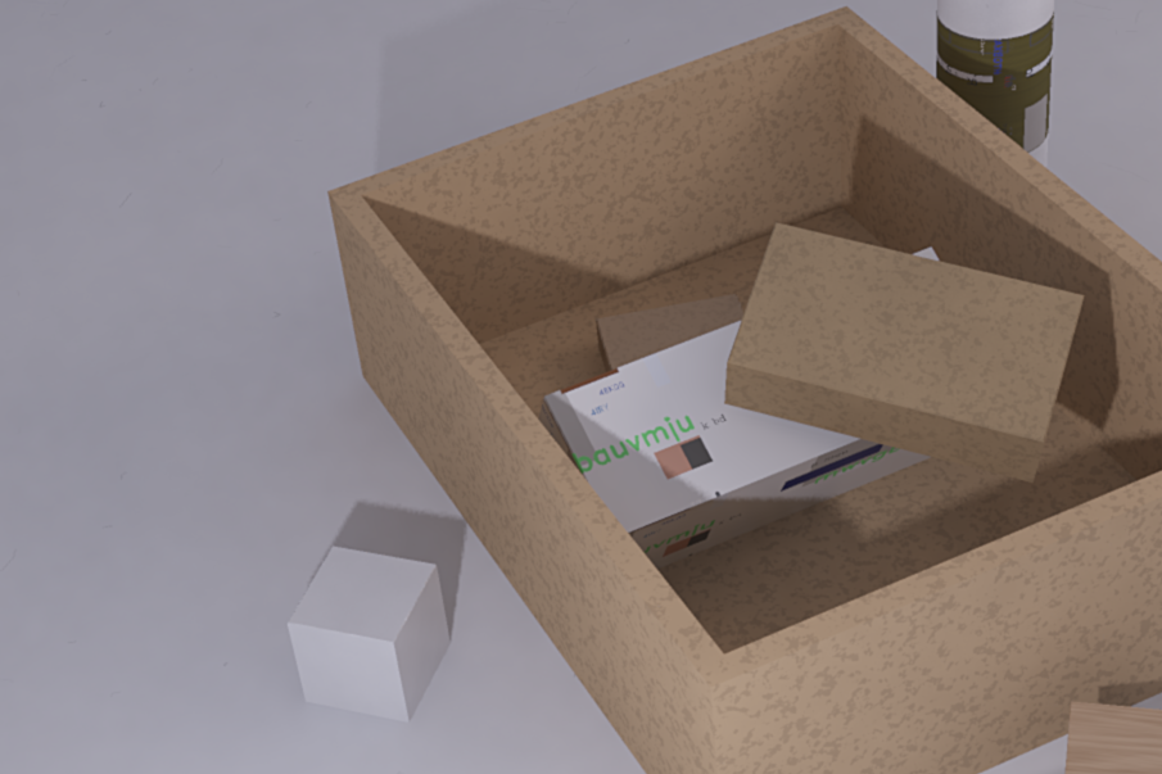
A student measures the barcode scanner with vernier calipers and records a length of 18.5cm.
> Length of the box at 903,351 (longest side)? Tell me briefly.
Around 14.1cm long.
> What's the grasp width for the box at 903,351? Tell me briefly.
Approximately 8.7cm.
